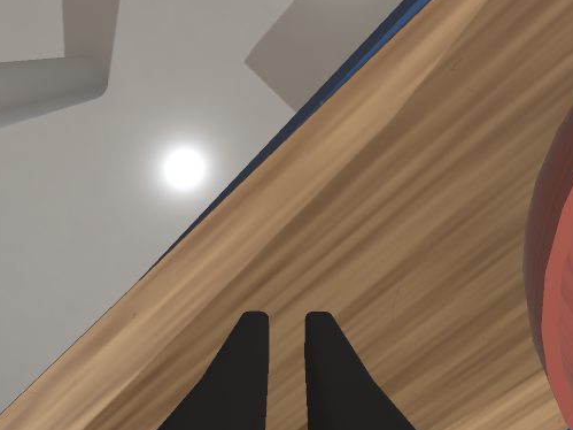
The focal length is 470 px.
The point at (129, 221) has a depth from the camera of 112 cm.
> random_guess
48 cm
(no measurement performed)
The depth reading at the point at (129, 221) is 112 cm.
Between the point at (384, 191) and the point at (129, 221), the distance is 106 cm.
